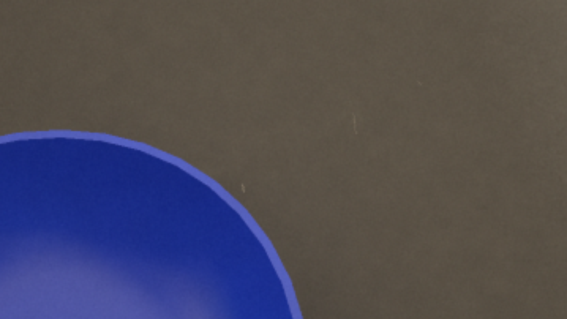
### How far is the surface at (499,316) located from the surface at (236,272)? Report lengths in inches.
Approx. 4.3 inches.

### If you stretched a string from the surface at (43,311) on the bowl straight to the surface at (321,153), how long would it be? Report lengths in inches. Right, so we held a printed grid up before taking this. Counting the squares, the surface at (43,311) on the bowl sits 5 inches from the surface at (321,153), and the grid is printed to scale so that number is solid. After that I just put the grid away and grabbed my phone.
5 inches.

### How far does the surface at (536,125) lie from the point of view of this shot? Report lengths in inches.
Approx. 11.2 inches.

